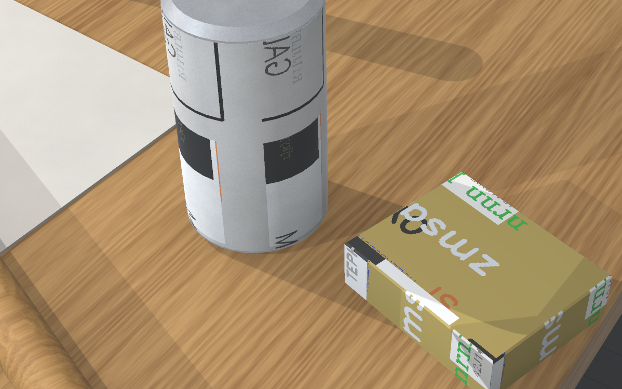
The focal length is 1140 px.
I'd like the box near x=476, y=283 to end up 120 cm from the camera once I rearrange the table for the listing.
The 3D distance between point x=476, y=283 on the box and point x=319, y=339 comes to 7 cm.
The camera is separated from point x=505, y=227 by 48.9 cm.
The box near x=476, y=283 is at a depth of 46.5 cm.
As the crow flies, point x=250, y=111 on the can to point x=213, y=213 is 6.3 cm.
